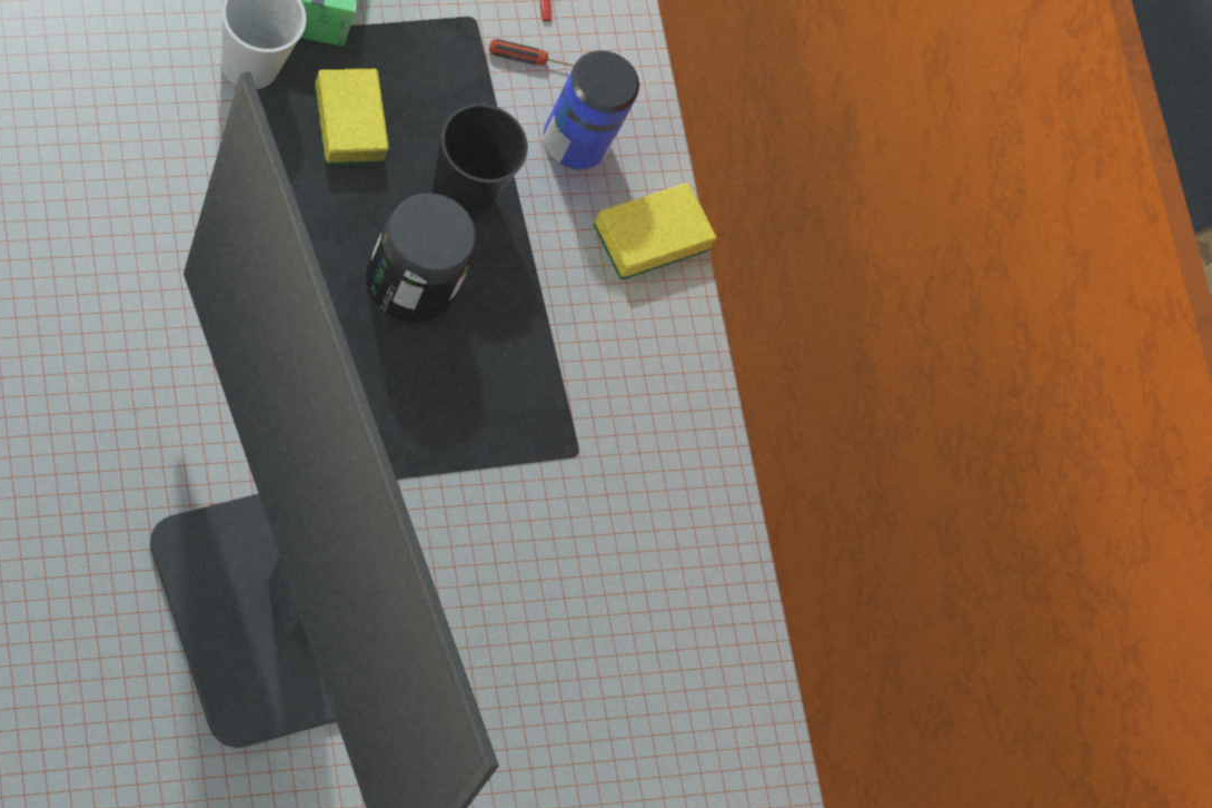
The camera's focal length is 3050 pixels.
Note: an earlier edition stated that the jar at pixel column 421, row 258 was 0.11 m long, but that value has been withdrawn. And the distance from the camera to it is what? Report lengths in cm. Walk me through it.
True size ≈ 12.4 cm
Edges: (397, 317), (446, 197)
Size in the image = √((446 − 397)² + (317 − 197)²) = 130 px
Depth = focal length × true size ÷ size in the image = 3050 × 12.4 ÷ 130 = 290.9 cm
